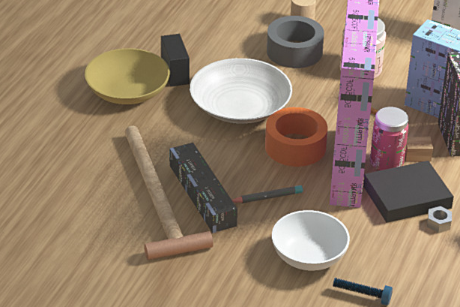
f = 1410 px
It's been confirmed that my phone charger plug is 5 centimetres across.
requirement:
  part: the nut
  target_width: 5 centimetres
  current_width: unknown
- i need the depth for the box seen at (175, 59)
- Somewhere near 263 centimetres.
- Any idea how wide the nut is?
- Probably around 4 centimetres.
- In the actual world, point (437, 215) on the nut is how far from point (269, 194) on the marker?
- I'd say 29 centimetres.
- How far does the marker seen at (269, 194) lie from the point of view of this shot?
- The camera is 241 centimetres from the marker seen at (269, 194).
